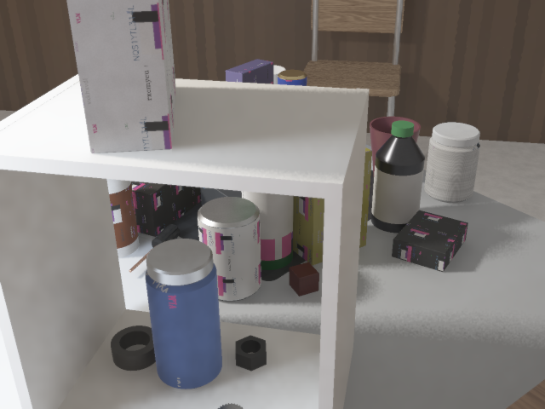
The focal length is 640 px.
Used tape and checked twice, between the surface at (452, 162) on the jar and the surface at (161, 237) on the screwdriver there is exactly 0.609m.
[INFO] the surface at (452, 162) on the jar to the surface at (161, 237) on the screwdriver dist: 0.609m
